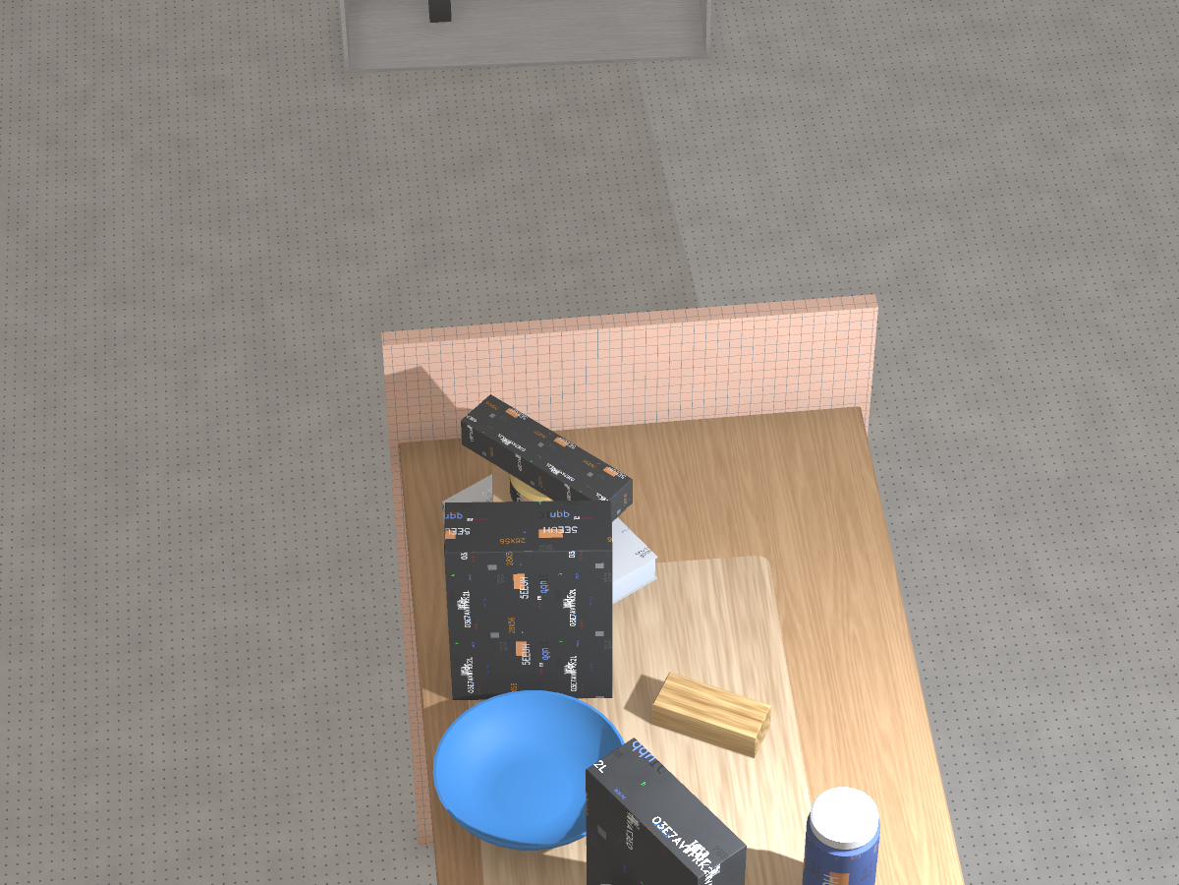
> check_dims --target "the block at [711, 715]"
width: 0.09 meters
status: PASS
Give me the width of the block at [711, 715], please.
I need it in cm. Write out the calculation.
Physical span = 9.0 cm (from the question)
So the width is 9.0 cm.
